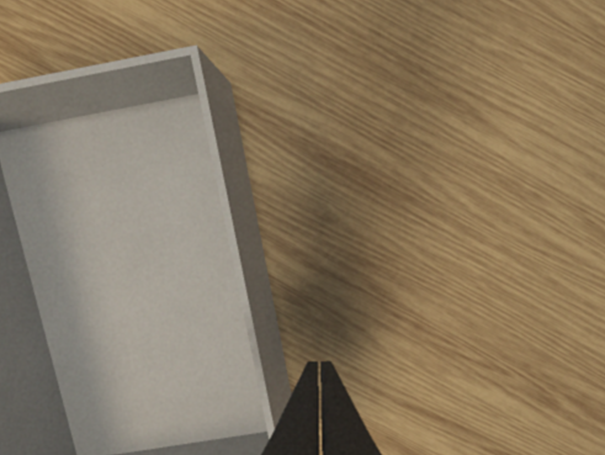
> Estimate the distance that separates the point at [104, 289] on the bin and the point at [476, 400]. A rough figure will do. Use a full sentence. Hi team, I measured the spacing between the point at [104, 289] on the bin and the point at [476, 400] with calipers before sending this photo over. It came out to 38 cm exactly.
Measured in 3D, the distance from the point at [104, 289] on the bin to the point at [476, 400] is 38 cm.
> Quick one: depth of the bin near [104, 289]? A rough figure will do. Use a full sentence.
The distance between the lens and the bin near [104, 289] is 34 cm.
